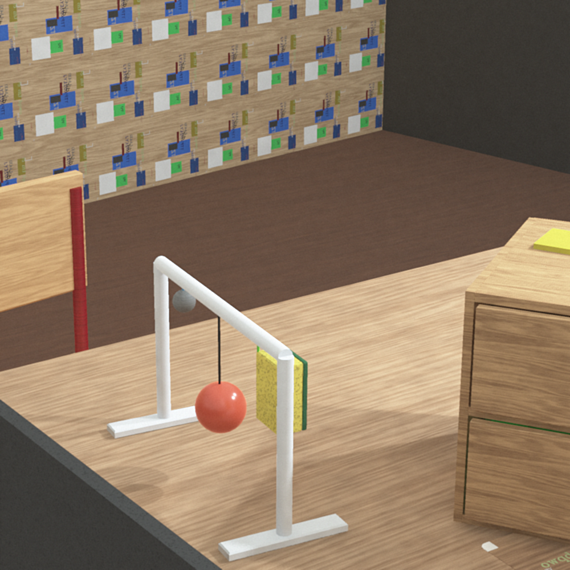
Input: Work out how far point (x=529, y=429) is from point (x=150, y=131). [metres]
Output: 4.23
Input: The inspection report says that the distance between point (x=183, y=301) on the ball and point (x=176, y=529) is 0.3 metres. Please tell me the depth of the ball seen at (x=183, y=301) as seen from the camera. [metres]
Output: 1.9
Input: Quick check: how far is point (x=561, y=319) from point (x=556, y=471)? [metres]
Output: 0.19
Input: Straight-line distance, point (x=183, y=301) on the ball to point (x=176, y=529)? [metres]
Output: 0.3
